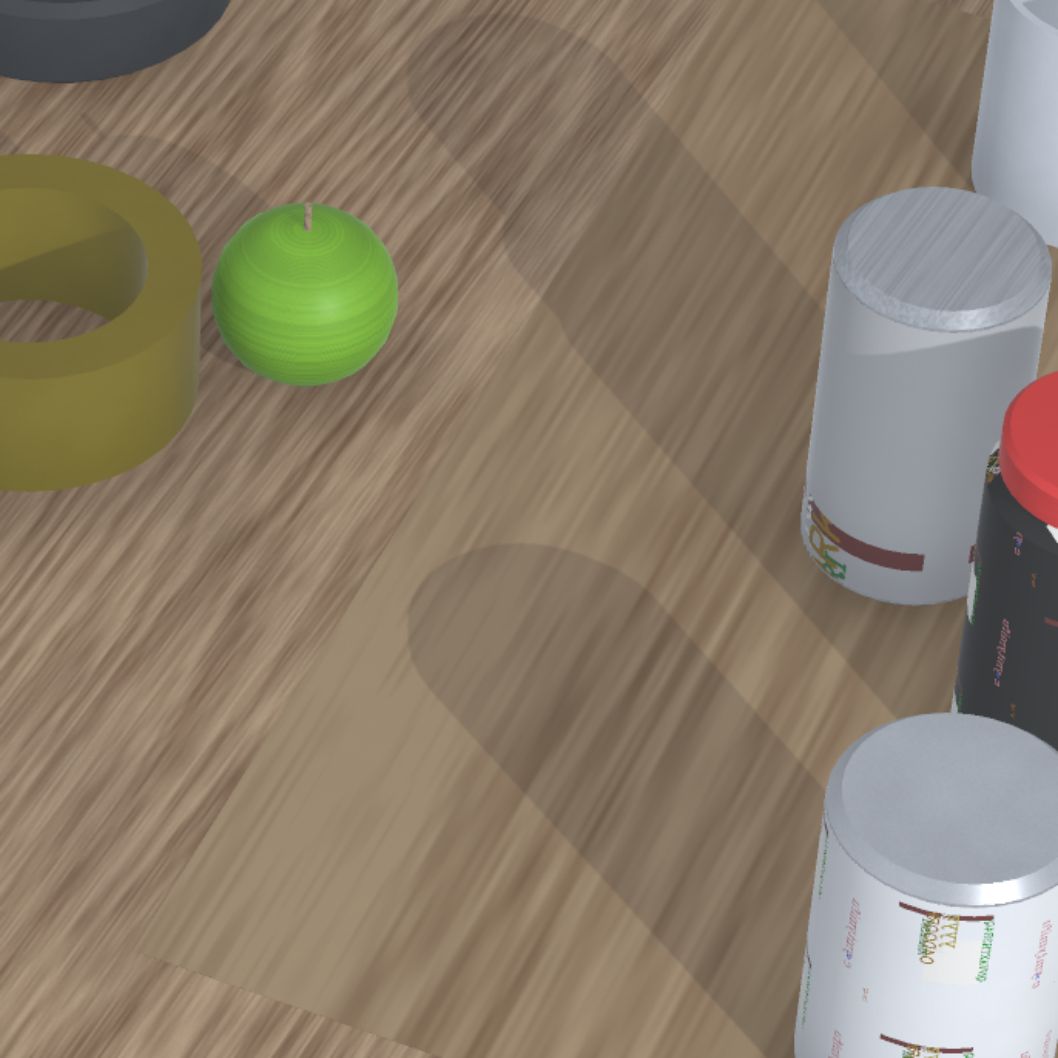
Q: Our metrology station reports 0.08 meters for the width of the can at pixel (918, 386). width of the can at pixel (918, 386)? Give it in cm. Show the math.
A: Actual span = 8.0 cm (as stated)
No estimate is needed, so the answer is 8.0 cm.
